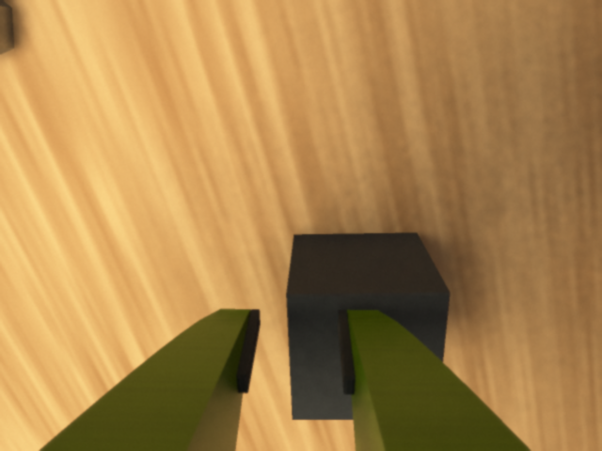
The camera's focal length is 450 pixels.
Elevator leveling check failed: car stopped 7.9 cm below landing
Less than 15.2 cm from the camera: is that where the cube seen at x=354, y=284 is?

yes

